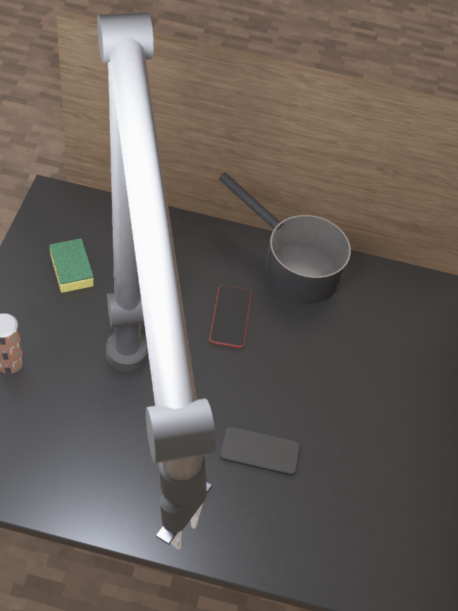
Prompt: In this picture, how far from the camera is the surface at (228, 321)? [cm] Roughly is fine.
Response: Around 177 centimetres

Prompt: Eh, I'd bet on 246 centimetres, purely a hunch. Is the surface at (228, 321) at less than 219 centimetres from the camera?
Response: Yes

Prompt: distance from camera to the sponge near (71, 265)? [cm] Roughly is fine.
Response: Around 178 centimetres

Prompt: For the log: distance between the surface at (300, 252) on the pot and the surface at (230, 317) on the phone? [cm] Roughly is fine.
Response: Around 25 centimetres

